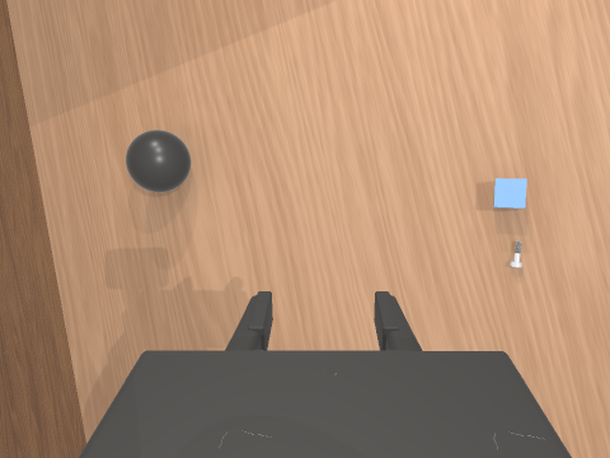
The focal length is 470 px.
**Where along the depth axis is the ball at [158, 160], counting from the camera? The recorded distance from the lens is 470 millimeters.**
470 millimeters.

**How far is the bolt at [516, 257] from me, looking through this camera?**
Roughly 400 millimeters.

